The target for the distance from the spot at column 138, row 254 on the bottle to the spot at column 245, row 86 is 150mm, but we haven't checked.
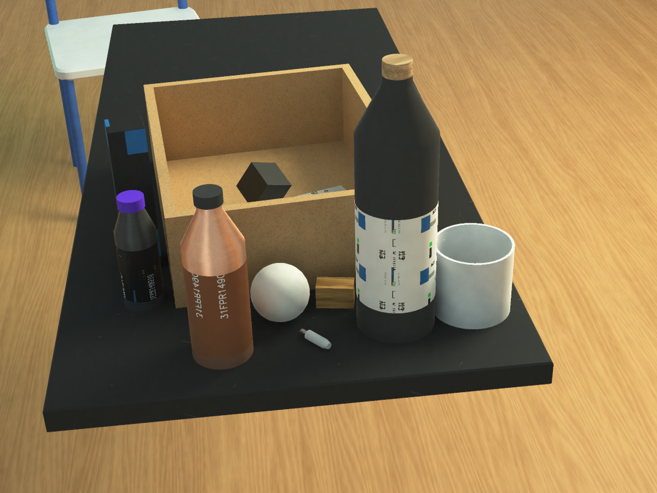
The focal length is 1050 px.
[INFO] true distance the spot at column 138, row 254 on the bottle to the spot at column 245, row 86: 427mm.
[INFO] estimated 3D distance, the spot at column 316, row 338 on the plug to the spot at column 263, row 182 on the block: 261mm.
